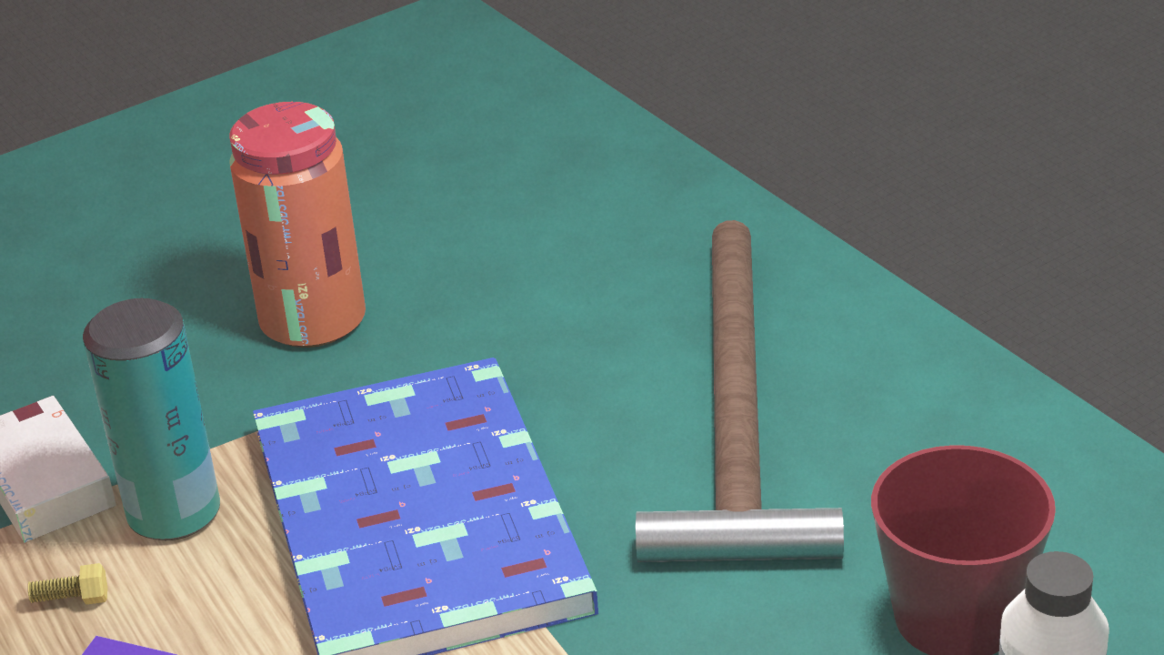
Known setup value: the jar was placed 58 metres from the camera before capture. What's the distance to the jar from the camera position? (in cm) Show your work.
58 metres can't be right, so I'll go by the picture.
Real size ≈ 15.1 cm
Endpoints: (278, 103), (314, 345)
Apparent size = √((314 - 278)² + (345 - 103)²) = 245 px
Focal length ≈ 2200 px
Depth = focal length × real size / apparent size = 2200 × 15.1 / 245 = 135.6 cm
